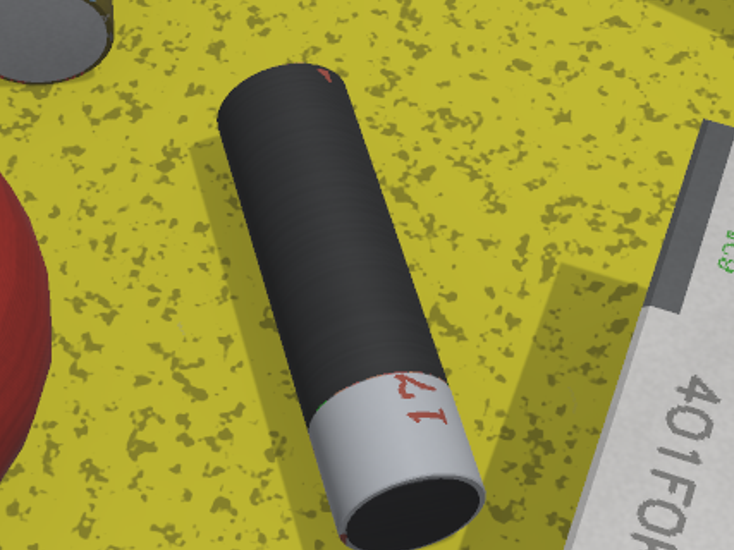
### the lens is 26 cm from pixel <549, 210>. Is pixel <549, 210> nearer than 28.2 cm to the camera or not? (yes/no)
yes

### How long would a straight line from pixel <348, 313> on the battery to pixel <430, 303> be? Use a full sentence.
Between pixel <348, 313> on the battery and pixel <430, 303>, the distance is 2.2 cm.

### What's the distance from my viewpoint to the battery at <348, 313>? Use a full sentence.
The depth of the battery at <348, 313> is 23.1 cm.

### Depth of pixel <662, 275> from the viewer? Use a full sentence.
Pixel <662, 275> sits 21.5 cm from the camera.

